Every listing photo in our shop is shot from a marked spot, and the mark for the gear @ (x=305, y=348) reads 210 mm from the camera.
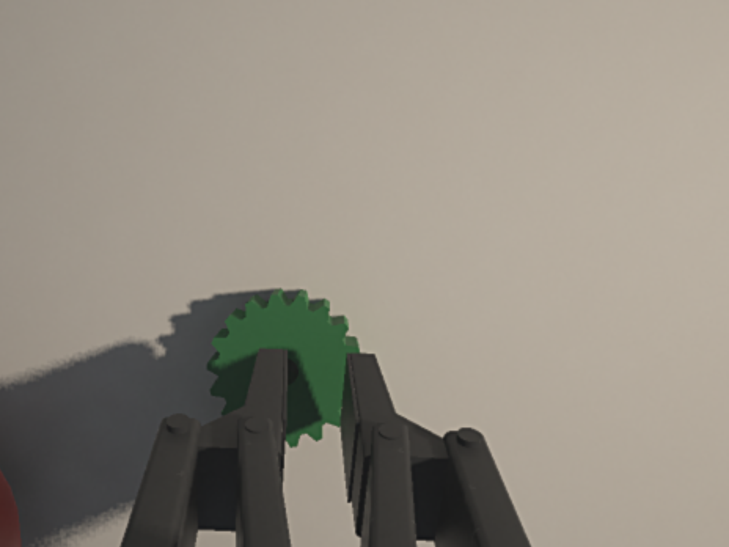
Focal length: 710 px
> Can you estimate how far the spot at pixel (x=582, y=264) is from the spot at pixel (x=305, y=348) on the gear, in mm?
Straight line: 88 mm.
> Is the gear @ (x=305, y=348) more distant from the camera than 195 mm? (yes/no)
Yes
